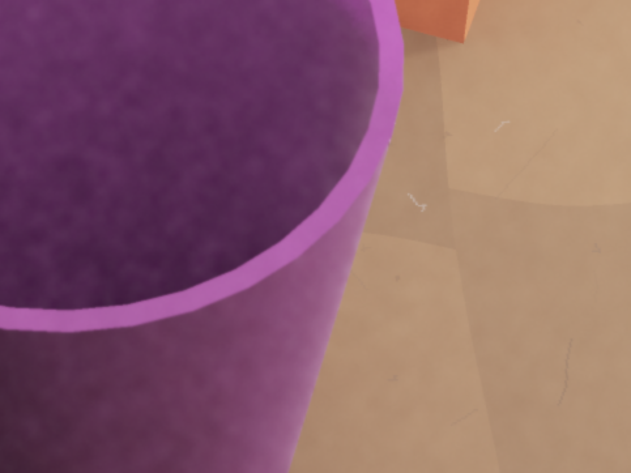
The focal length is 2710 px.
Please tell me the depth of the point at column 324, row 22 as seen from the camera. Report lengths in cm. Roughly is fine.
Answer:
roughly 36 cm
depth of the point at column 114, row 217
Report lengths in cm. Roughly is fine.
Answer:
roughly 42 cm
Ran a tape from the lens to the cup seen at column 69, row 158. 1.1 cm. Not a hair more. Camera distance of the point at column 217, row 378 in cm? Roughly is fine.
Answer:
roughly 34 cm
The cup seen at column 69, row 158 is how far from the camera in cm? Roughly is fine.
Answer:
1.1 cm can't be right. It looks like about 41 cm.
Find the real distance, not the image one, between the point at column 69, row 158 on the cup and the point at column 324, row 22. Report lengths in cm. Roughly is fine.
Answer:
roughly 6 cm
